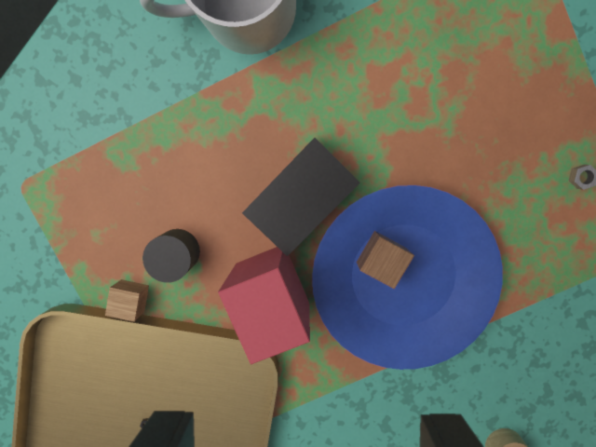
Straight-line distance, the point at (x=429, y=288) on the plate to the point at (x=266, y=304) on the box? 0.17 meters
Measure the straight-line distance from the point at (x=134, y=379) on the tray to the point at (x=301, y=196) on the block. 0.245 meters
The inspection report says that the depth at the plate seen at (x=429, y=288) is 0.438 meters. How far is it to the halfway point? 0.219 meters
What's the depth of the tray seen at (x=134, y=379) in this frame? 0.458 meters
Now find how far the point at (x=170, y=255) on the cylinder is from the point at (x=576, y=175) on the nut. 0.36 meters
